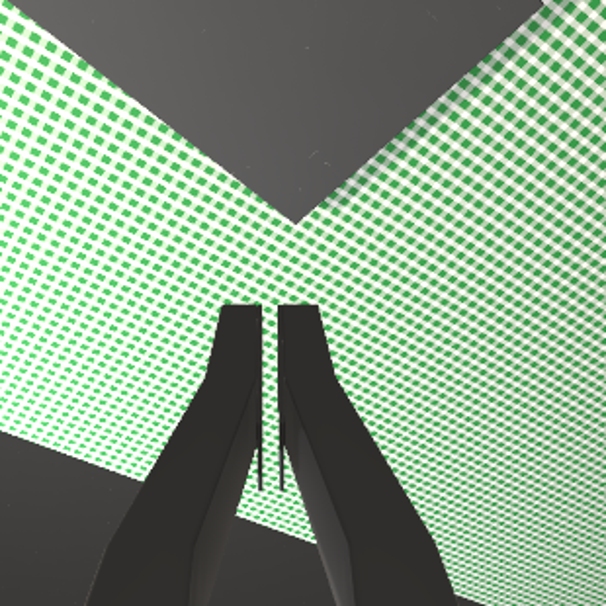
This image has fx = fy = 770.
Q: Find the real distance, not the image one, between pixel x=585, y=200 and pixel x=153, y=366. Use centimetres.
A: 29.1 cm
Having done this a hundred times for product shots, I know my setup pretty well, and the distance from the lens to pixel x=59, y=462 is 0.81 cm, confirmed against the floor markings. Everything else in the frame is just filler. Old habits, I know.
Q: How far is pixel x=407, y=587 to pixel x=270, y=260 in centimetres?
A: 37 cm
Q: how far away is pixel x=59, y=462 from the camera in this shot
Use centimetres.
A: About 160.3 cm, going by the photo. Is 0.81 cm a typo?
